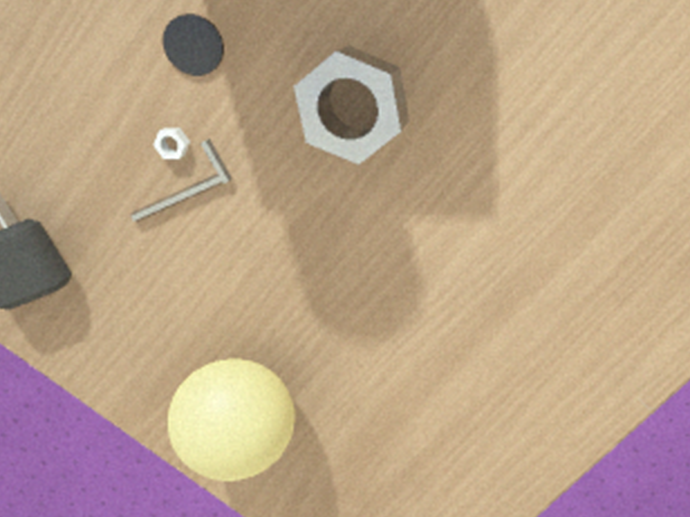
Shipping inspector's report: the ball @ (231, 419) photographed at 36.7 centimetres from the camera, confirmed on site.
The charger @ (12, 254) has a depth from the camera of 39.6 centimetres.
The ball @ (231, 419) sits 36.7 centimetres from the camera.
